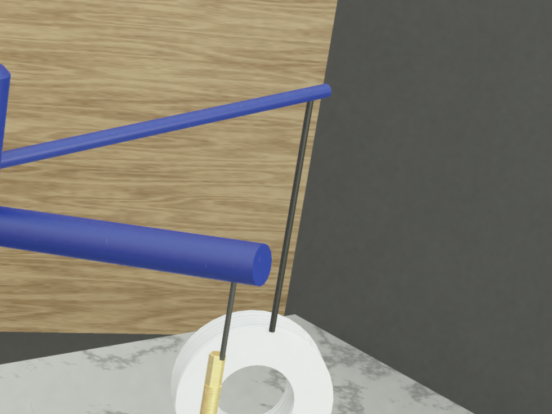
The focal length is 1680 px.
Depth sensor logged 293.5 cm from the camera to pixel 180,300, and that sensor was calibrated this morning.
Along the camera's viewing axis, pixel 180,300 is 293.5 cm out.
